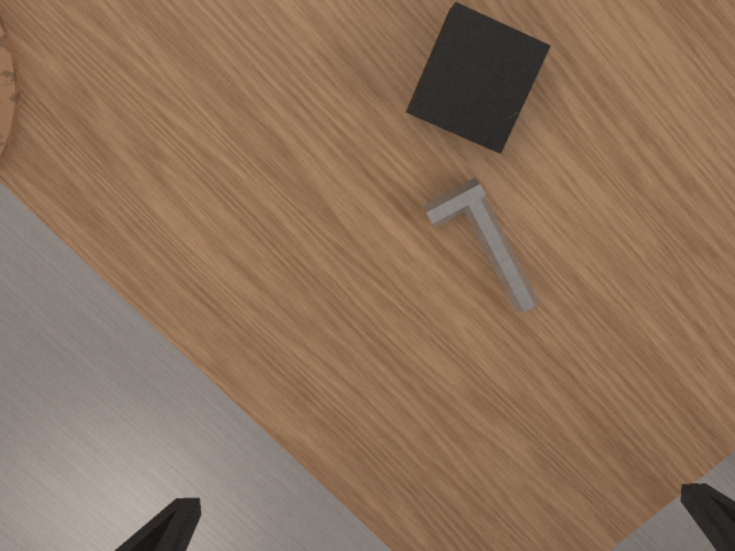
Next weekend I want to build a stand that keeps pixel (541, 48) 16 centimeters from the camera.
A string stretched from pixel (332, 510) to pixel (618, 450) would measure 11.1 centimeters.
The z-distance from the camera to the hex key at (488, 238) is 25.2 centimeters.
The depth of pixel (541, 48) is 22.8 centimeters.
